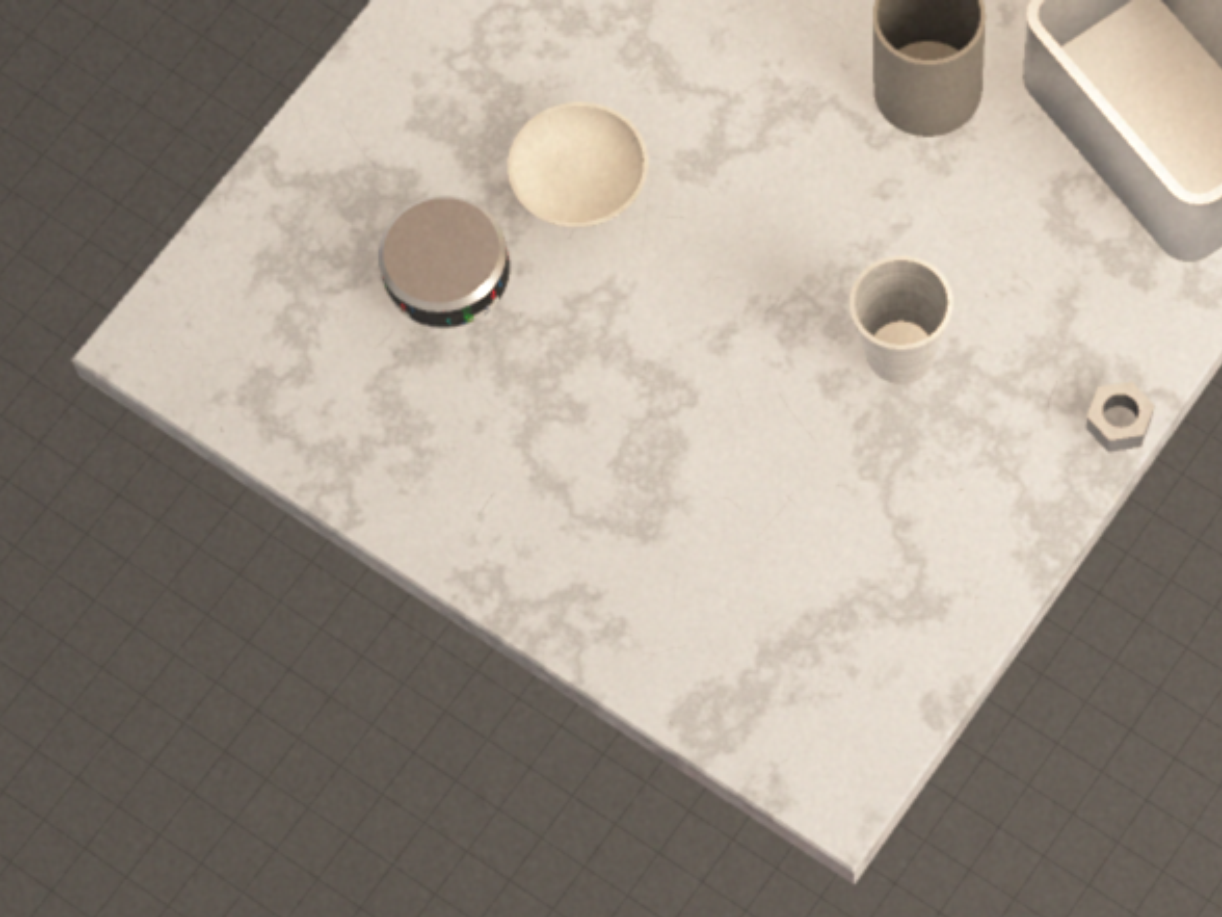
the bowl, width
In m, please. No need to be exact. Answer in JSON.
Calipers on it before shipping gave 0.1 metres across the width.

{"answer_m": 0.1}

